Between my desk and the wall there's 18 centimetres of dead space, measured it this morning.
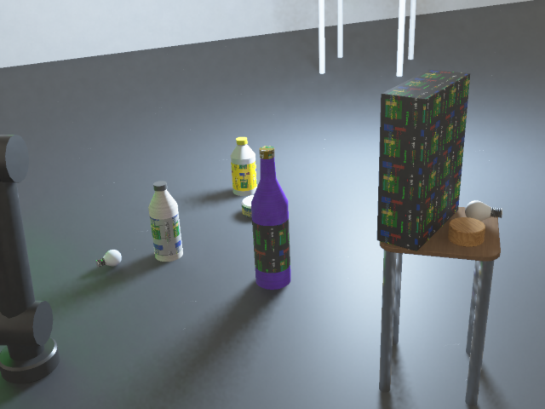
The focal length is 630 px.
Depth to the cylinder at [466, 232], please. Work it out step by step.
Physical span ≈ 4.8 cm
Edges: (449, 230), (484, 233)
Apparent span = √((484 − 449)² + (233 − 230)²) = 35 px
Depth = focal length × physical span ÷ apparent span = 630 × 4.8 ÷ 35 = 86.4 cm
